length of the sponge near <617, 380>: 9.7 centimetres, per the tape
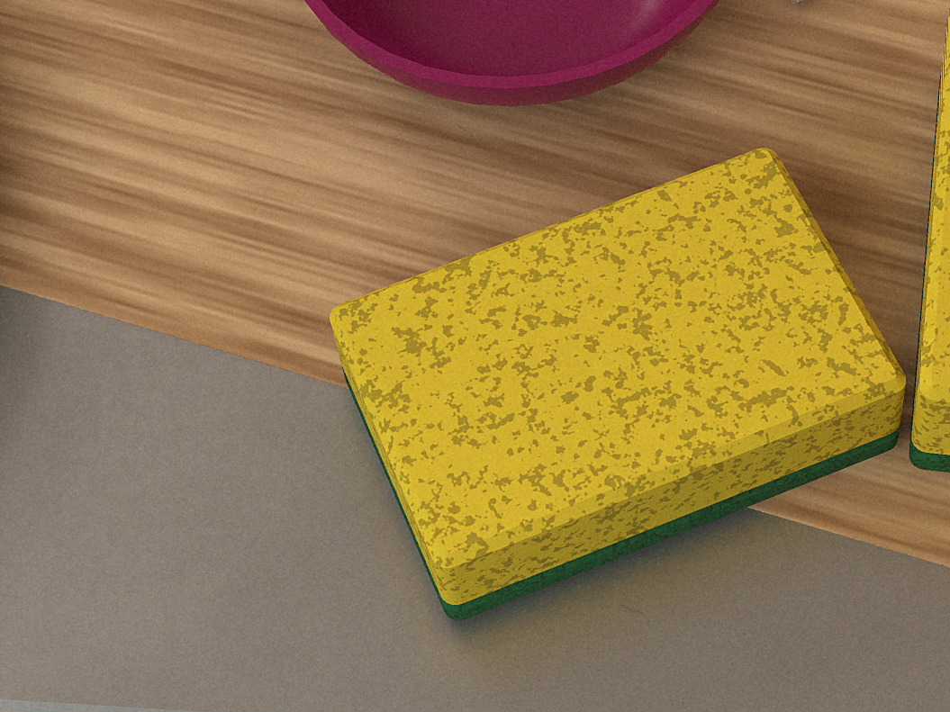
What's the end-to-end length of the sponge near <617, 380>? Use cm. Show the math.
Real size ~ 9.7 cm (your figure)
Answer: 9.7 cm
